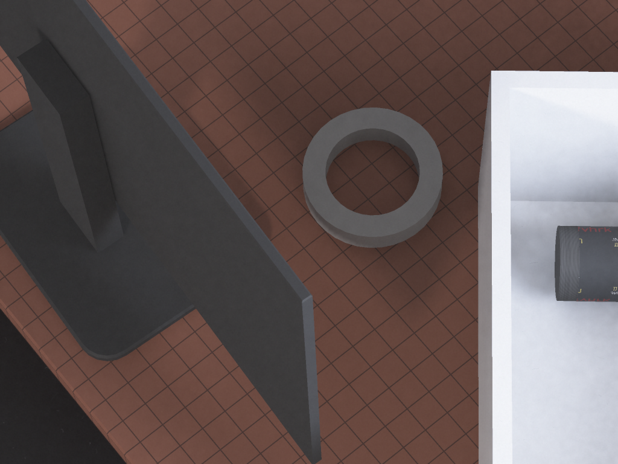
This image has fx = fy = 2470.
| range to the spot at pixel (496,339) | 5.7 feet |
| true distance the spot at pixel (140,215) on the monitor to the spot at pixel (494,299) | 1 foot |
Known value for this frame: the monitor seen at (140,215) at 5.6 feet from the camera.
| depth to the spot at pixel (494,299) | 5.2 feet |
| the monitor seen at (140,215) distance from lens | 5.6 feet |
